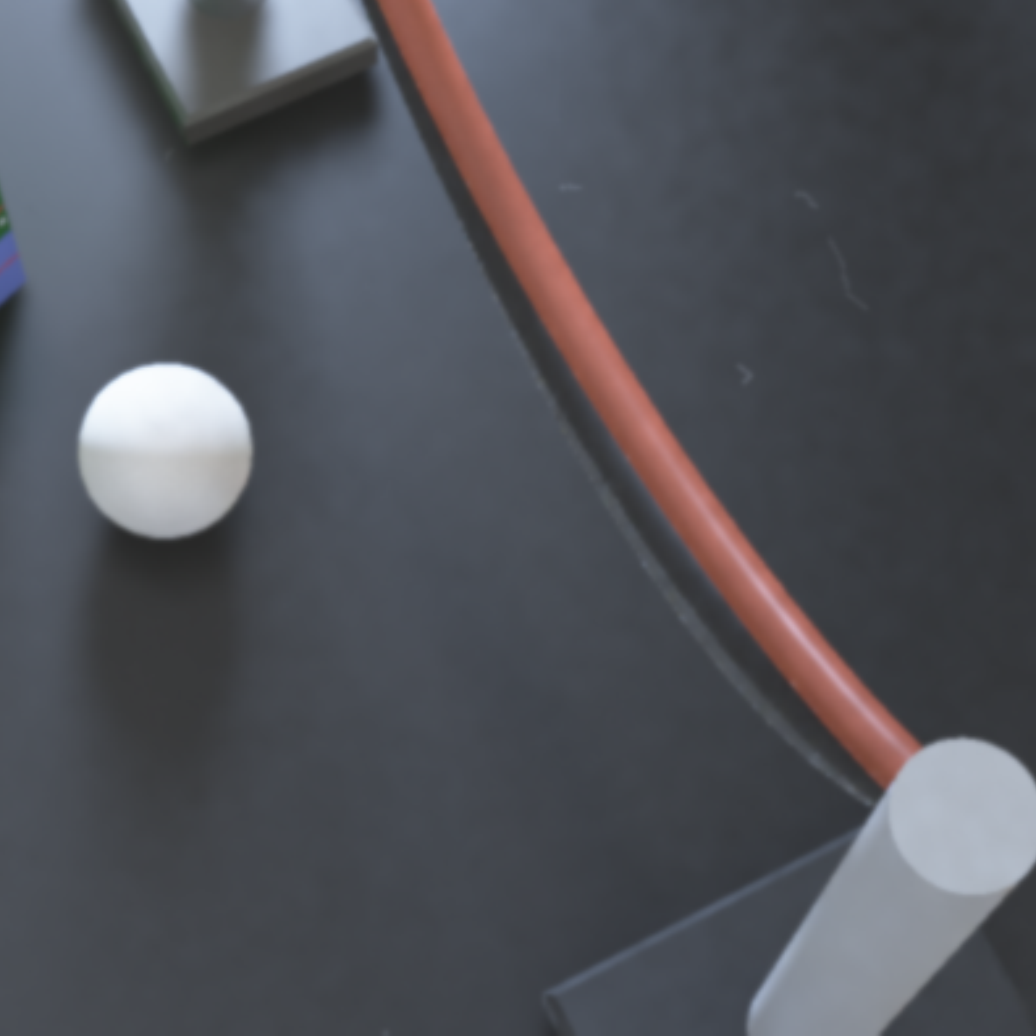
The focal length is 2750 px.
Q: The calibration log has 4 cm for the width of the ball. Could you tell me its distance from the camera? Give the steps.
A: Real span = 4.0 cm (given)
Edge pixels: (89, 413), (239, 488)
Span in pixels = sqrt((239 - 89)**2 + (488 - 413)**2) = 168 px
Depth = focal length * real span / span in pixels = 2750 * 4.0 / 168 = 65.5 cm
